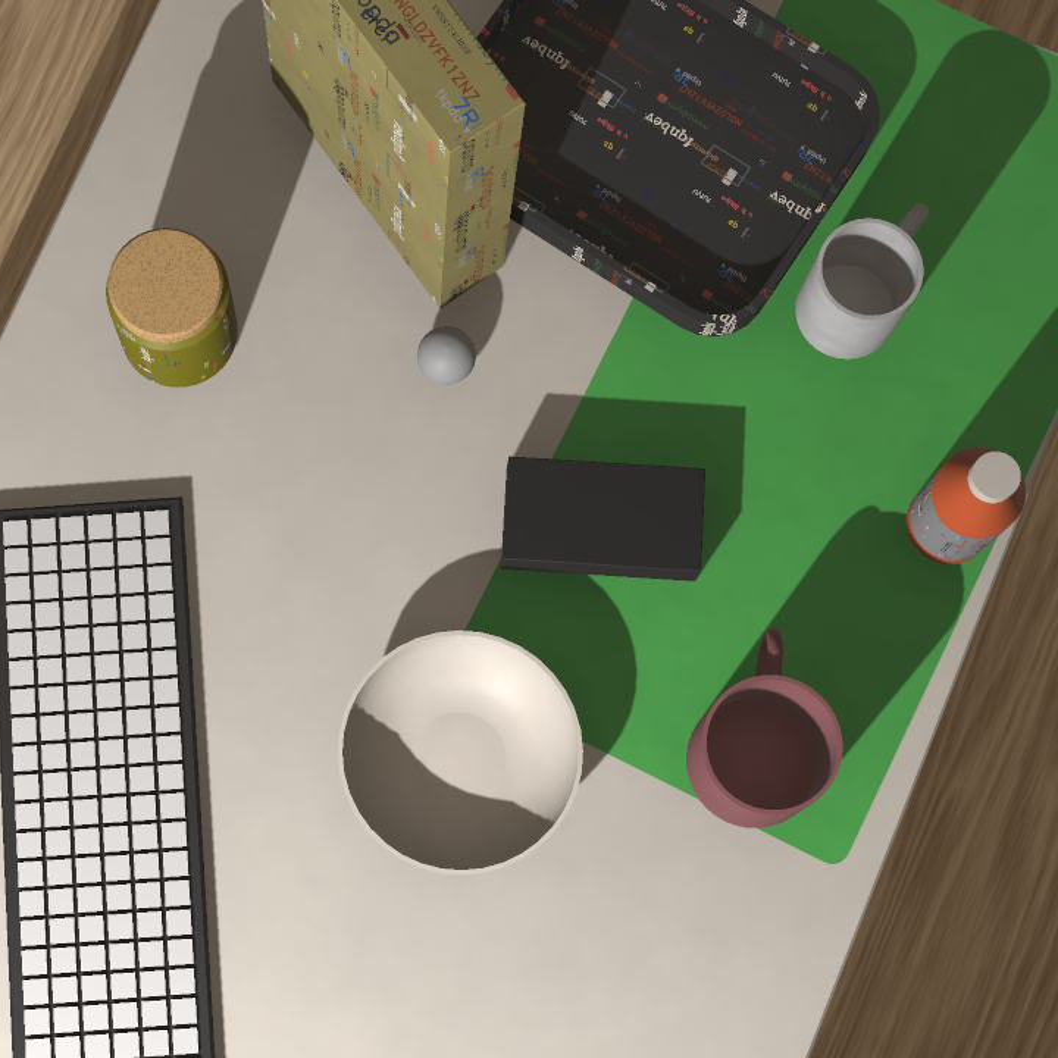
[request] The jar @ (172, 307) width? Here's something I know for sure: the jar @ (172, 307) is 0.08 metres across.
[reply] 0.08 metres
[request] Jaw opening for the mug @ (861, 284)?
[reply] 0.07 metres
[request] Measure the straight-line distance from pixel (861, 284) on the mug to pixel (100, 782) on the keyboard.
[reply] 0.64 metres
